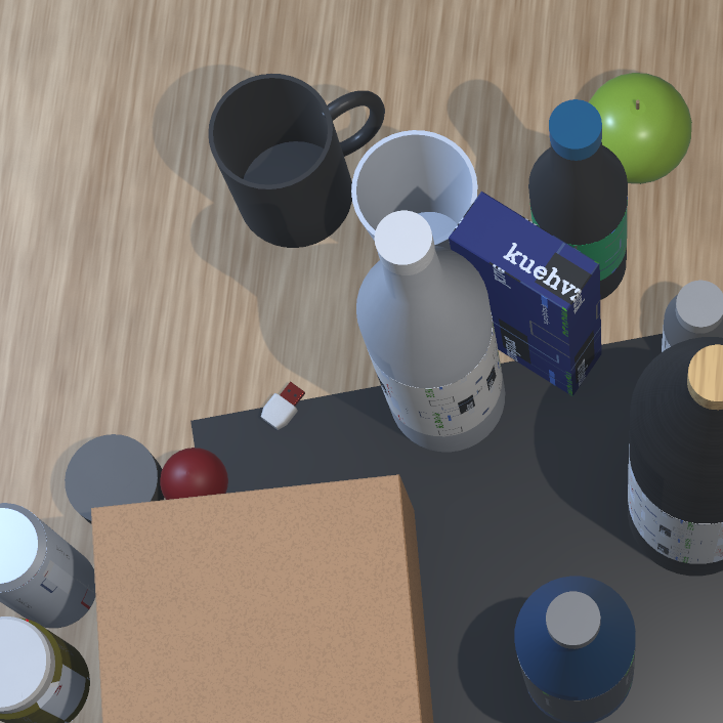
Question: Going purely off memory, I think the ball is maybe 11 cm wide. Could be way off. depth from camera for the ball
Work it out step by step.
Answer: True size ≈ 4.0 cm
Opposite edges: (161, 475), (225, 468)
Size in pixels = √((225 - 161)² + (475 - 468)²) = 64 px
Focal length ≈ 2140 px
Distance = focal length × true size / size in pixels = 2140 × 4.0 / 64 = 133.8 cm
